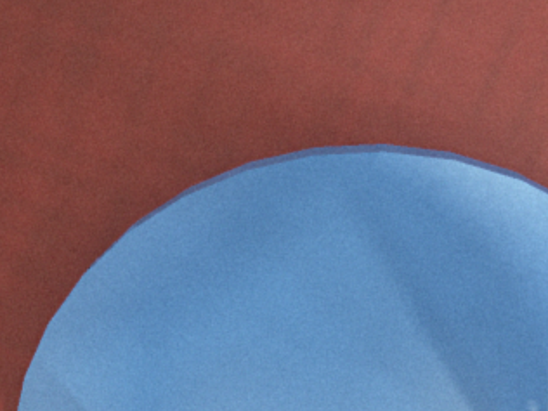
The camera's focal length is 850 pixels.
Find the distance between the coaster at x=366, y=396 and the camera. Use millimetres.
105 mm
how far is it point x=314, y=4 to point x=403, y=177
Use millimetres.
22 mm
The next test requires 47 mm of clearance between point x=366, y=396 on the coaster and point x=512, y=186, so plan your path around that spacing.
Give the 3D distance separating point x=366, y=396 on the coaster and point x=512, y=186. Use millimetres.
32 mm
